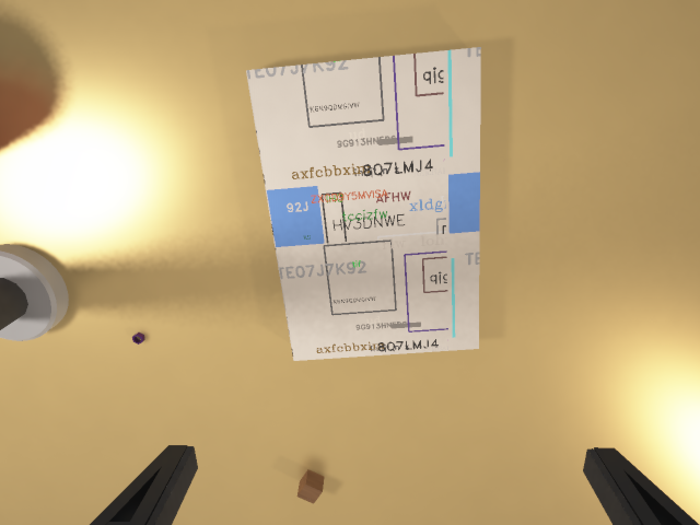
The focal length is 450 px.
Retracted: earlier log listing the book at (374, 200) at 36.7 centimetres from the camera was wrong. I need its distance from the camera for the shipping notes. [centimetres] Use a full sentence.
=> The z-distance from the camera to the book at (374, 200) is 36.1 centimetres.
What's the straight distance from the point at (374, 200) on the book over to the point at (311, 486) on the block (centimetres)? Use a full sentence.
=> As the crow flies, the point at (374, 200) on the book to the point at (311, 486) on the block is 31.3 centimetres.
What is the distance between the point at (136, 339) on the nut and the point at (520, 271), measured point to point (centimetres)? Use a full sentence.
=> Measured point to point, the point at (136, 339) on the nut and the point at (520, 271) are 36.7 centimetres apart.
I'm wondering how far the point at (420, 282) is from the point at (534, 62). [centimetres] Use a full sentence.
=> The direct distance between the point at (534, 62) and the point at (420, 282) works out to 19.2 centimetres.
